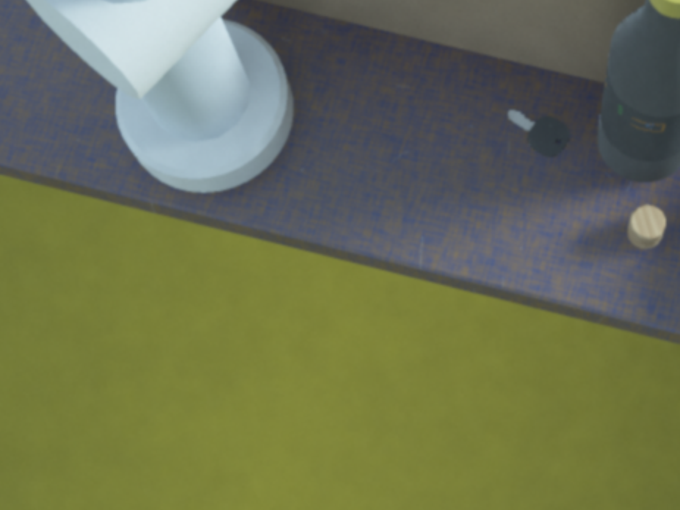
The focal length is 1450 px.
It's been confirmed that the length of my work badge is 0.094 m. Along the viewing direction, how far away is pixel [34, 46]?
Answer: 0.996 m.
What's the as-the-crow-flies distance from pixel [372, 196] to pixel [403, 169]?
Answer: 0.027 m.
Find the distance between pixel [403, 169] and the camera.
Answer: 0.94 m.
